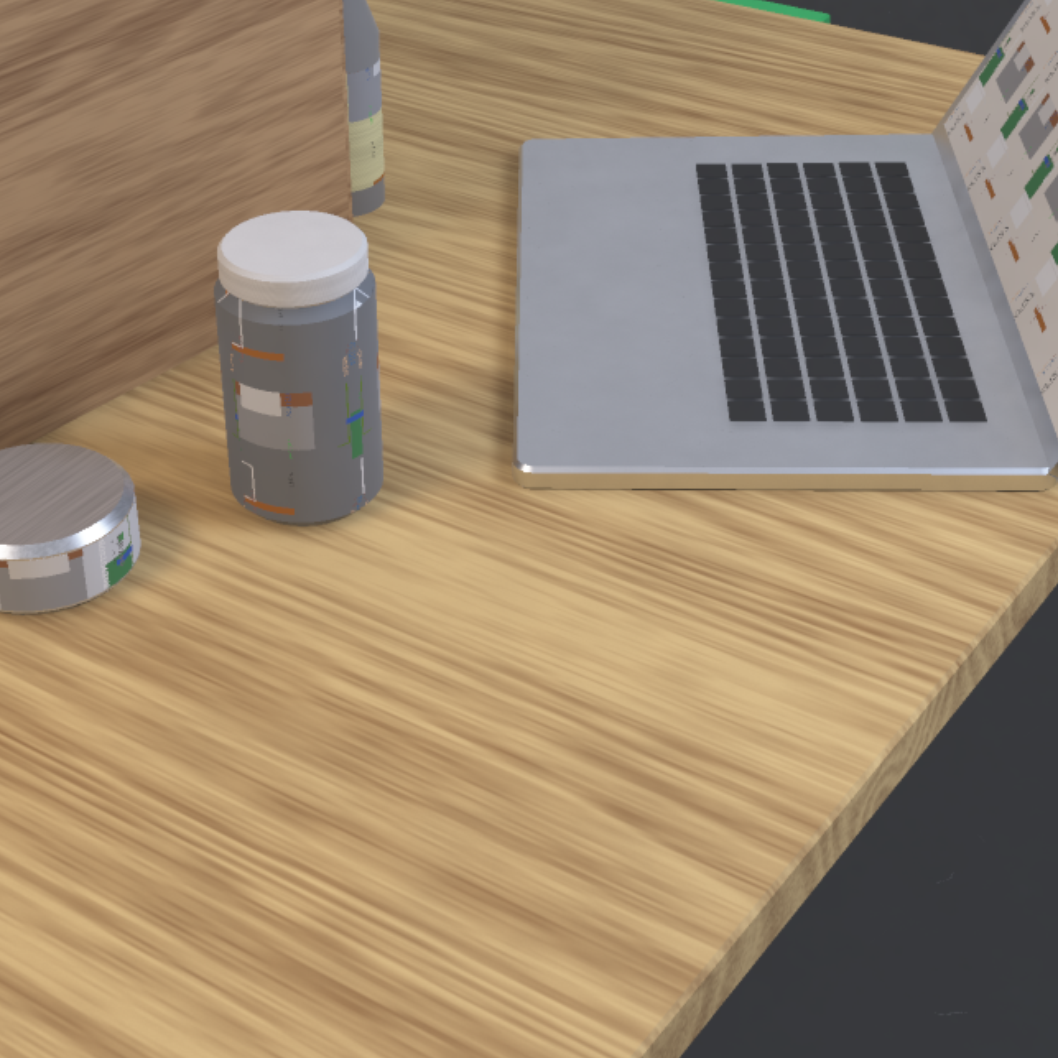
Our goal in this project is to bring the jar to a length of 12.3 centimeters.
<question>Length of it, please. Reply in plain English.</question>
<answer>The true length of the jar, not its pixel size, is 13.3 centimeters.</answer>
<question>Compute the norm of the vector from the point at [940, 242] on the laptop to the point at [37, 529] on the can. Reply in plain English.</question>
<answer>The Euclidean distance from the point at [940, 242] on the laptop to the point at [37, 529] on the can measures 49.8 centimeters.</answer>
